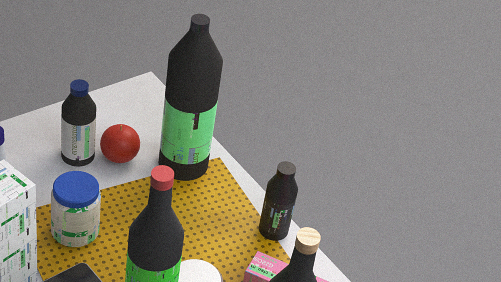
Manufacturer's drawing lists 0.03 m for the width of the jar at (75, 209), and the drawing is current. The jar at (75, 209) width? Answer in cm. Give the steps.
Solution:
Actual size = 3.0 cm (as stated)
So the width is 3.0 cm.
